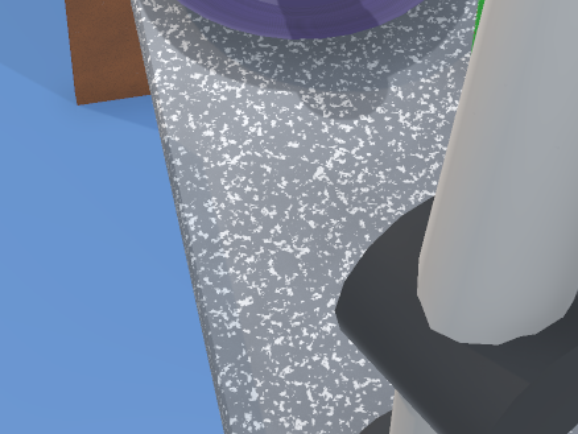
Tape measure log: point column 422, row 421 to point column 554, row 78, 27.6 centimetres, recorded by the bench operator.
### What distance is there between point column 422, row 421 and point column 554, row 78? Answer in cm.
27.6 centimetres

